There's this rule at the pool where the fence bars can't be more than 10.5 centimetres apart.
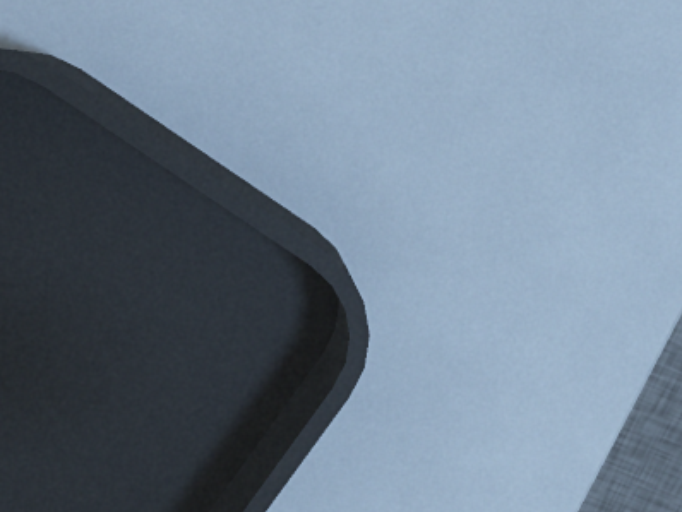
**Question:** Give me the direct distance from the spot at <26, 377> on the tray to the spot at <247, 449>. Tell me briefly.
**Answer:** Straight line: 6.1 centimetres.

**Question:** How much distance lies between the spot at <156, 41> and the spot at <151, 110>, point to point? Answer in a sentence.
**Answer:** I'd say 1.7 centimetres.

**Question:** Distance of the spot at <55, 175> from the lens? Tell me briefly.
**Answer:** 22.7 centimetres from the camera.

